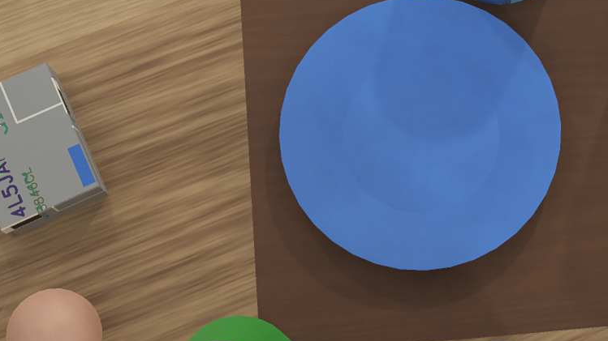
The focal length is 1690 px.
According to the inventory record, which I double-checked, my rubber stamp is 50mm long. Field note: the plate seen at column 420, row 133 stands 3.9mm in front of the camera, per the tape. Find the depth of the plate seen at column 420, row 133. I think there's been a mix-up: it looks like 1091mm, not 3.9mm.
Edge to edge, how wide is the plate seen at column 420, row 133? 178mm
